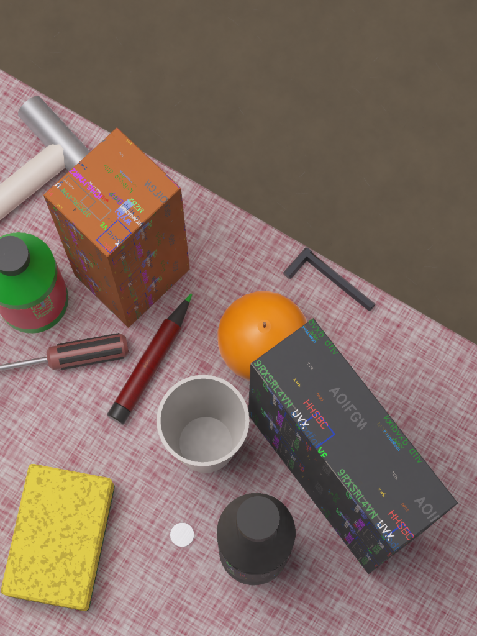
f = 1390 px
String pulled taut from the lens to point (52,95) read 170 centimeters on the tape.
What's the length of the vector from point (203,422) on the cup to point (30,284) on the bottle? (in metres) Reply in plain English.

In the real scene, point (203,422) on the cup and point (30,284) on the bottle are separated by 0.164m, point to point.

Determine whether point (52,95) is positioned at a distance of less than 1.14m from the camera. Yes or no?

no

